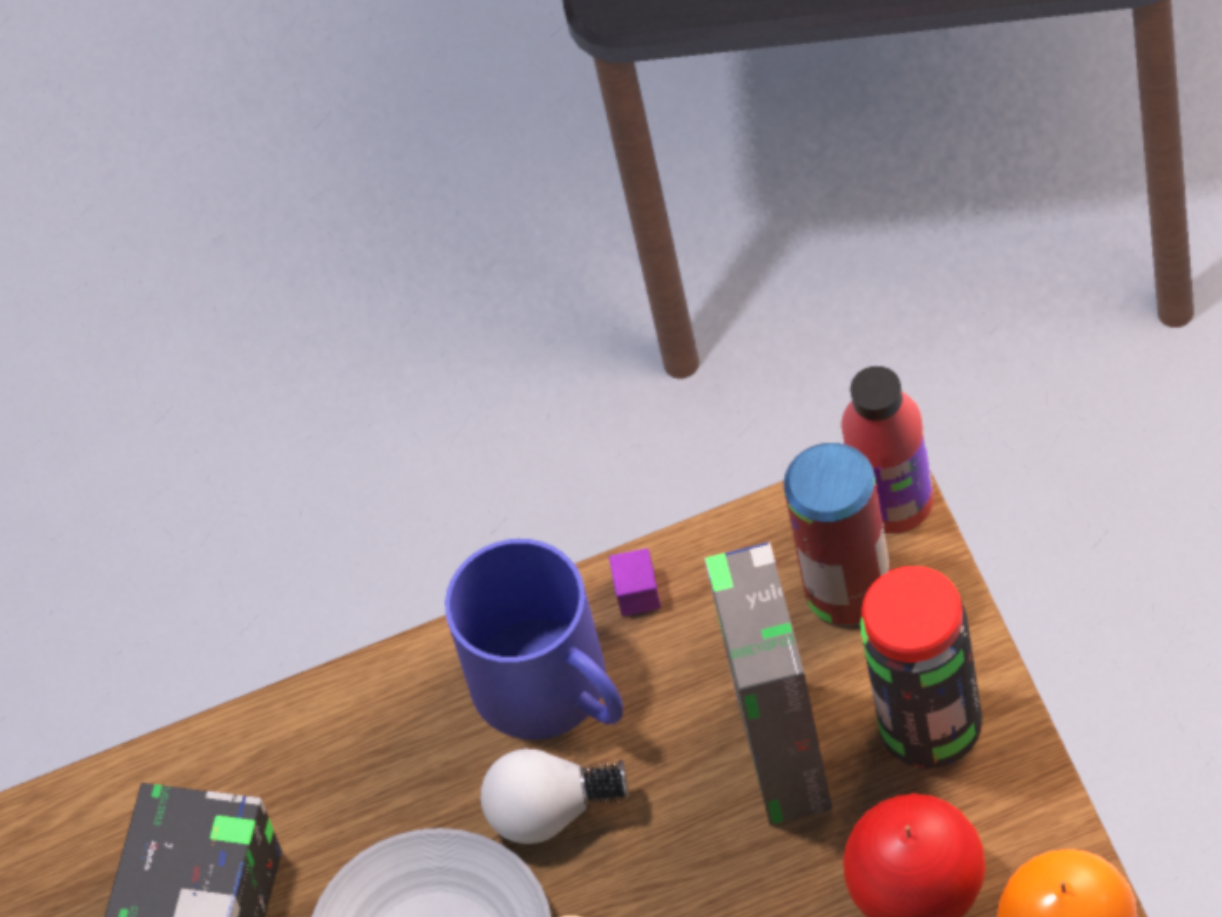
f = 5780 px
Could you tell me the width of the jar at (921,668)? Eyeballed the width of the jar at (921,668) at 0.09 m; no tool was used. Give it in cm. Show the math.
Depth ≈ 331.2 cm
Edges: (868, 676), (973, 658)
Span in pixels = √((973 - 868)² + (676 - 658)²) = 107 px
Actual span = depth · span in pixels / focal length = 331.2 · 107 / 5780 = 6.1 cm
